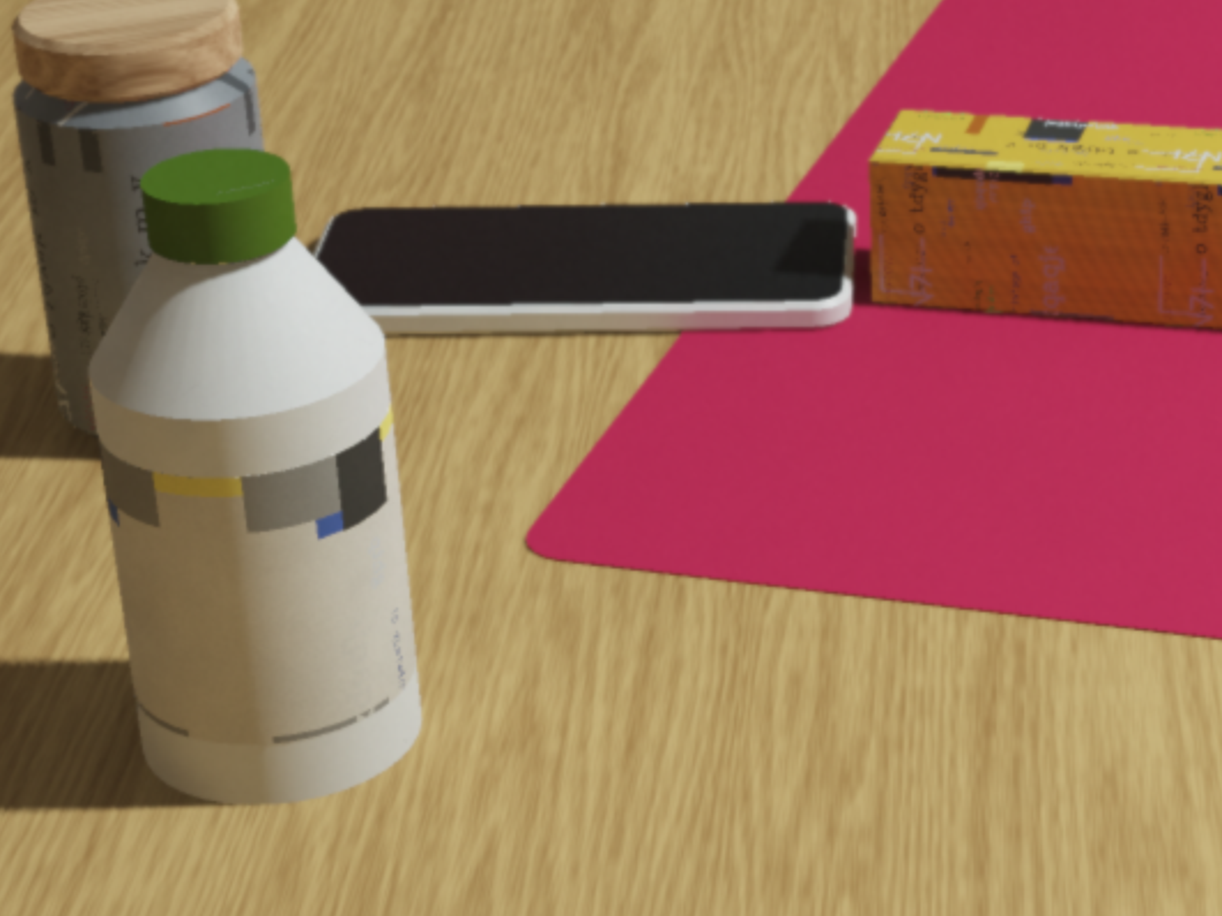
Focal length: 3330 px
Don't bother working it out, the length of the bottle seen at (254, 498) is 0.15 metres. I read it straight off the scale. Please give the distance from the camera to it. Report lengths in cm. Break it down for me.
Actual size = 15.0 cm, as given
Edges: (210, 149), (291, 802)
Size in the image = √((291 - 210)² + (802 - 149)²) = 658 px
Depth = focal length · actual size / size in the image = 3330 · 15.0 / 658 = 75.9 cm
